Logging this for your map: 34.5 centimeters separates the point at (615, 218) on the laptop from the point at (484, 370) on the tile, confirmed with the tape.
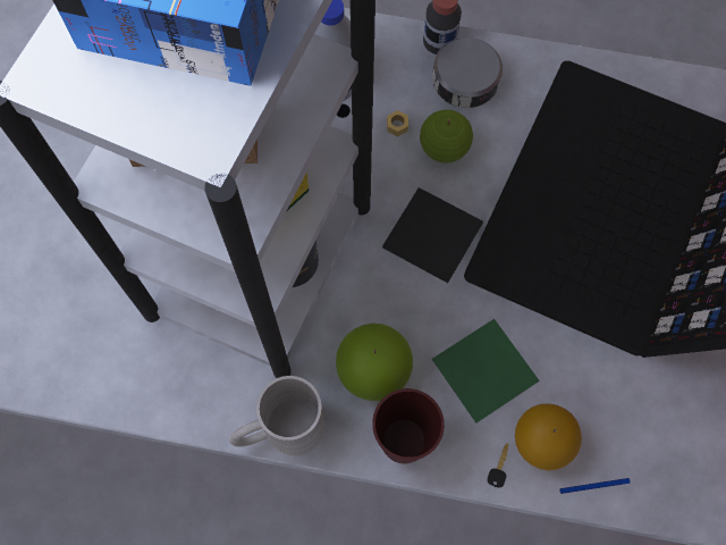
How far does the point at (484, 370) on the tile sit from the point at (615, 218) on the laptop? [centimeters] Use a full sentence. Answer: Taking depth into account, the point at (615, 218) on the laptop and the point at (484, 370) on the tile are 34.5 centimeters apart.
